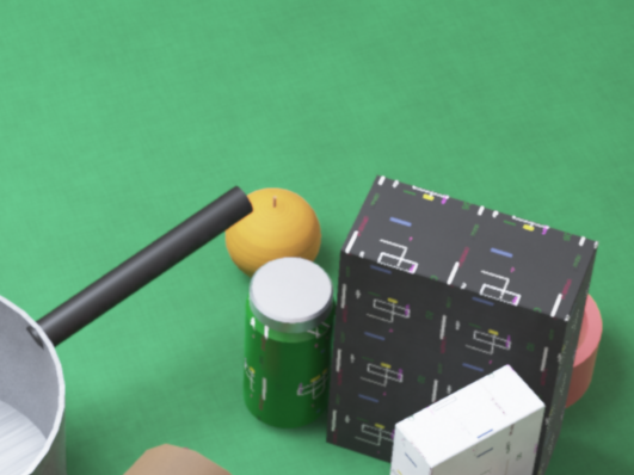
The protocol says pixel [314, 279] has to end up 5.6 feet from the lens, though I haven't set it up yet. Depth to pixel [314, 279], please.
5.2 feet
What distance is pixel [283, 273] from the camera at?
5.2 feet
